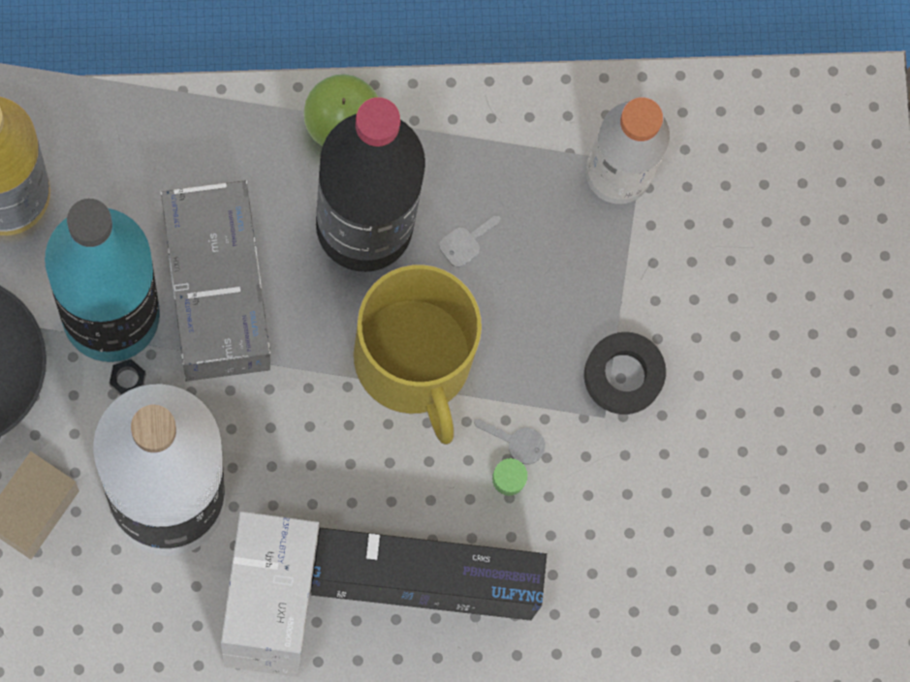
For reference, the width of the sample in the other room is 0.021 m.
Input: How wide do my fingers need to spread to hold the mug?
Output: About 0.09 m across.
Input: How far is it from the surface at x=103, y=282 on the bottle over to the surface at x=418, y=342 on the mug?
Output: ~0.31 m
